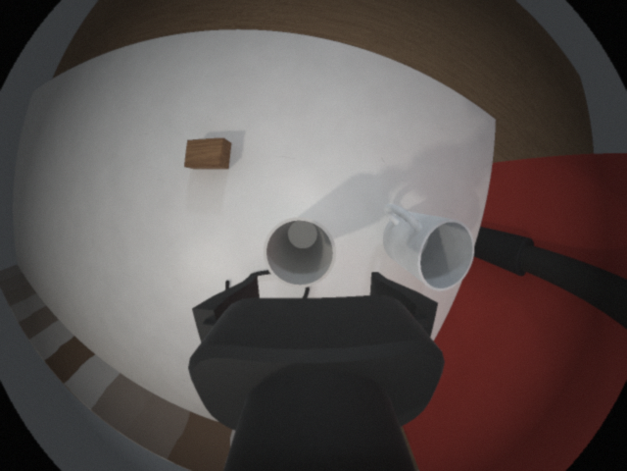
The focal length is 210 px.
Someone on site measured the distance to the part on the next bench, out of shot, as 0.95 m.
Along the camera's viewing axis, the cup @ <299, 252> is 0.29 m out.
